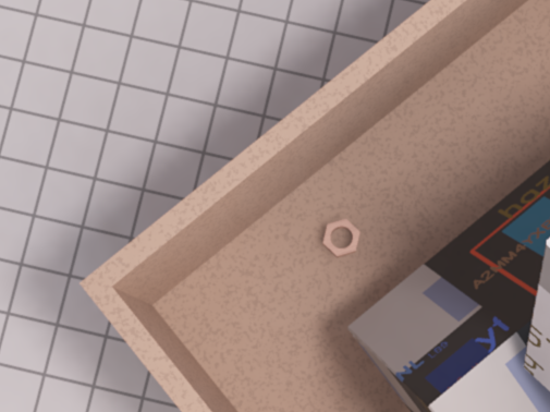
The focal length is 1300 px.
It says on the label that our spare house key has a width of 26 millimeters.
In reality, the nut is 18 millimeters wide.
